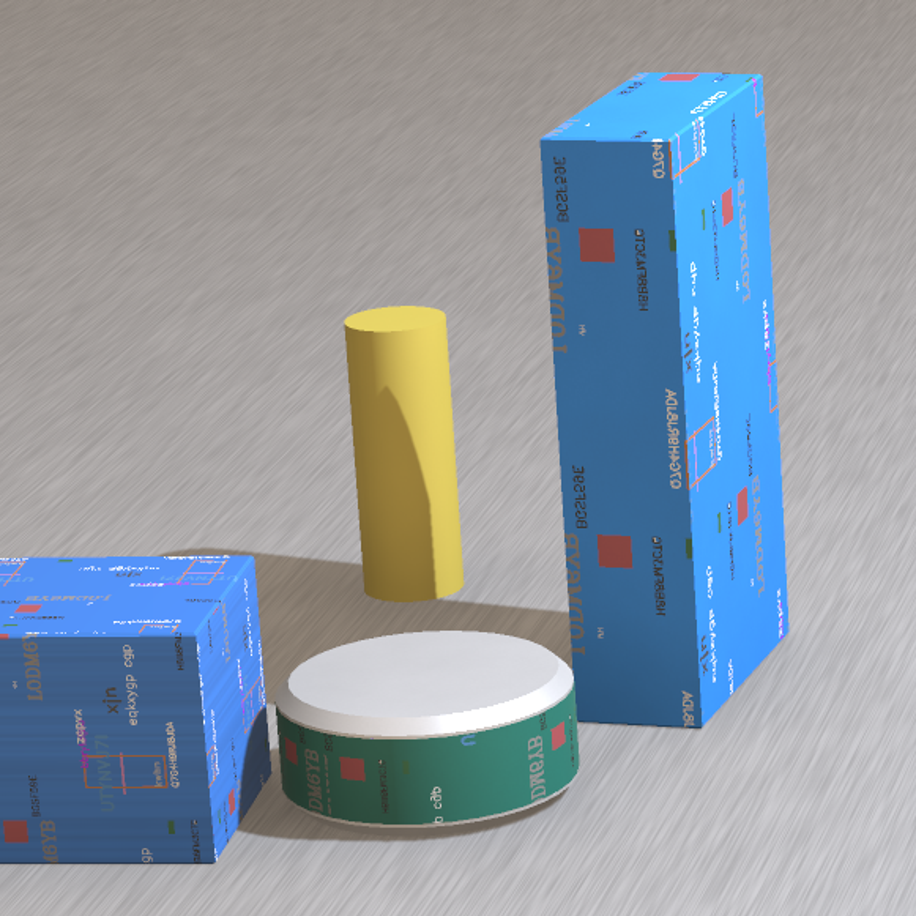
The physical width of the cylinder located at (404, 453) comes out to 0.03 m.
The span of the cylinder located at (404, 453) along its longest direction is 0.1 m.
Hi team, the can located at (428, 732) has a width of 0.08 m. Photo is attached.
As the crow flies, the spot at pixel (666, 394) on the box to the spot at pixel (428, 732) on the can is 0.12 m.
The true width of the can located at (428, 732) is 0.08 m.
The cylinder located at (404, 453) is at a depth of 1.49 m.
